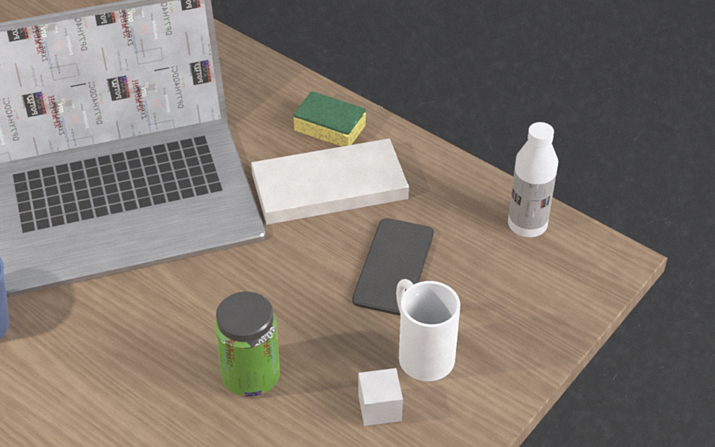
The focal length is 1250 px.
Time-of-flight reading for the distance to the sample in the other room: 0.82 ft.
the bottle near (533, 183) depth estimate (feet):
5
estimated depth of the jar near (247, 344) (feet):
5
